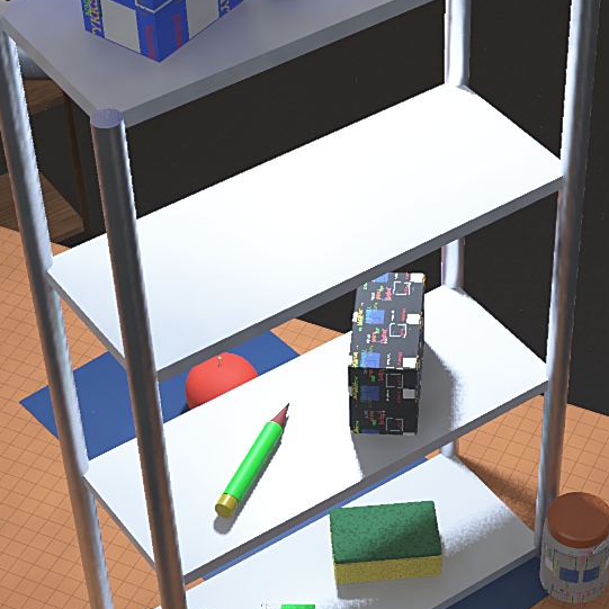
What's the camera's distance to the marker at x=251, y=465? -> 5.1 ft
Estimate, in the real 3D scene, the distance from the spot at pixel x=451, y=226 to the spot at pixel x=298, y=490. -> 0.9 ft
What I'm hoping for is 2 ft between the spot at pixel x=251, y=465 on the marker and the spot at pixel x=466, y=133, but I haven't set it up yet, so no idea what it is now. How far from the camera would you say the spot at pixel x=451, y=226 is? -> 4.7 ft
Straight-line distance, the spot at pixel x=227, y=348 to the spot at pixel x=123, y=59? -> 0.8 ft
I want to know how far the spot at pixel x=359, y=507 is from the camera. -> 5.9 ft
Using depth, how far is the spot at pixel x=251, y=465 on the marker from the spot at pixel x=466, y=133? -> 1.1 ft
